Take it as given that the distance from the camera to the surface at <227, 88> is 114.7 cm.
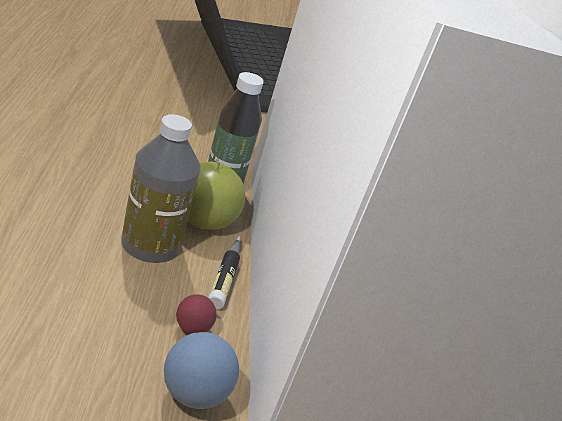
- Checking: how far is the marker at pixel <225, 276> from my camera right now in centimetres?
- It's 75 cm away.
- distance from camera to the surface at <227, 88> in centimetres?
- The camera is 114.7 cm from the surface at <227, 88>.
